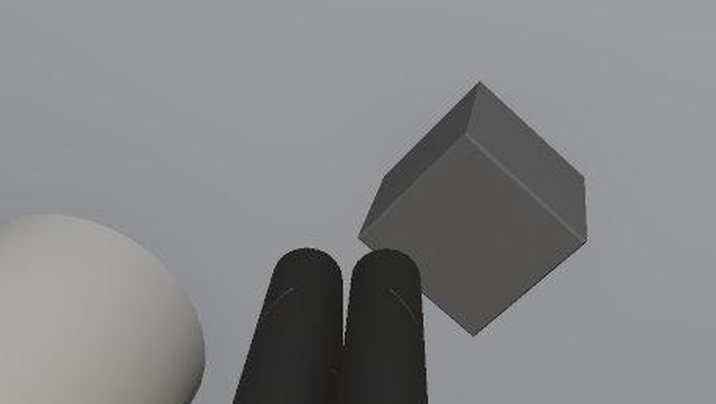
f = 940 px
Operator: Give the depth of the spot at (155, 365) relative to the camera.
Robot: 27.1 centimetres
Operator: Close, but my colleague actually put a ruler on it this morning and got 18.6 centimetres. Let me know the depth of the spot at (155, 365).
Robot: 18.6 centimetres
